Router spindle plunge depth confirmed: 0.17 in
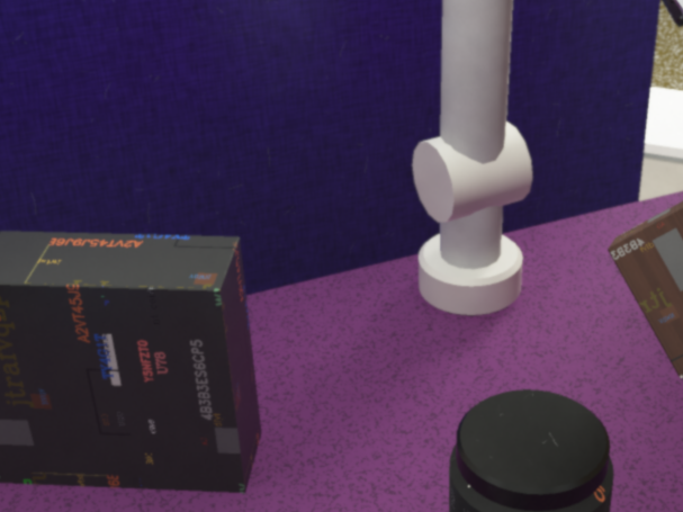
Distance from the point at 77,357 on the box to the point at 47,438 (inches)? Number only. 2.8
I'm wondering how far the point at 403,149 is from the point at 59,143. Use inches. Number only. 13.1
